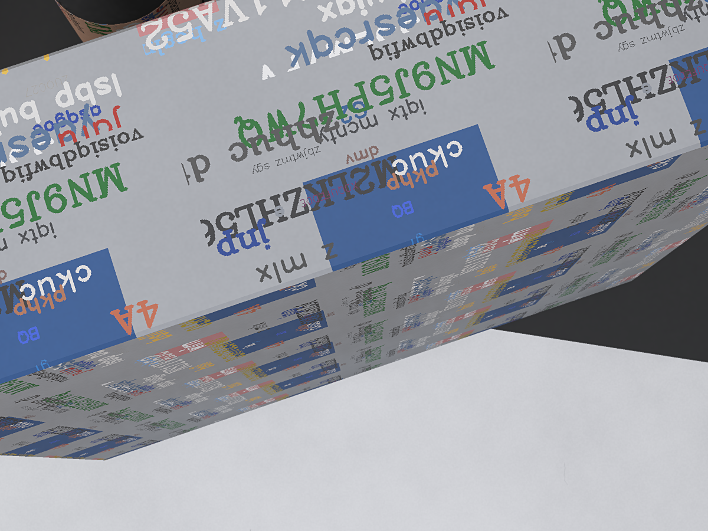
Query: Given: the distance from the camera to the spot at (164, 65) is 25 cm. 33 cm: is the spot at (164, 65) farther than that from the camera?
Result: no
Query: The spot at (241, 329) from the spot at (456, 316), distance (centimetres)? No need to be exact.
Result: about 14 cm
